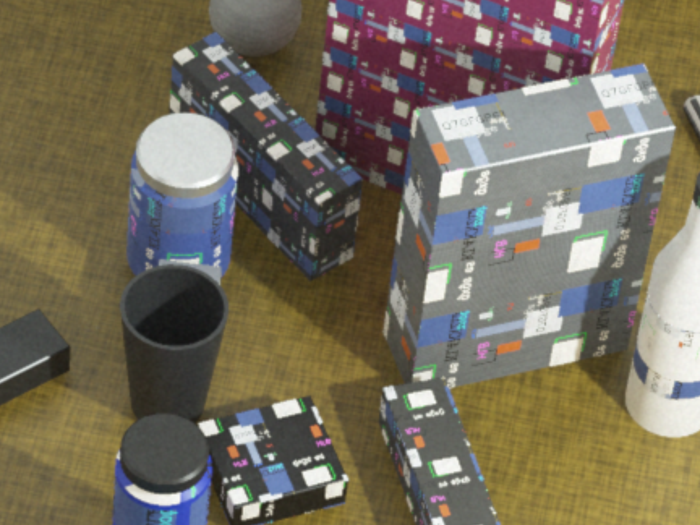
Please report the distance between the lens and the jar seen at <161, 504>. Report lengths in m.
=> 2.57 metres
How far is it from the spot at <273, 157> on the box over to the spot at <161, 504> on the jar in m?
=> 0.32 metres
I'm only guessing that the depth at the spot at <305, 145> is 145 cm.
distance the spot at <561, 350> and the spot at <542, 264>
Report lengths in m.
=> 0.1 metres
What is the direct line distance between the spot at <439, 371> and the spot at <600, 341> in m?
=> 0.12 metres
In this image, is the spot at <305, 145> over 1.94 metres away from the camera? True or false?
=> True
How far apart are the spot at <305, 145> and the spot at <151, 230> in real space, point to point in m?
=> 0.12 metres
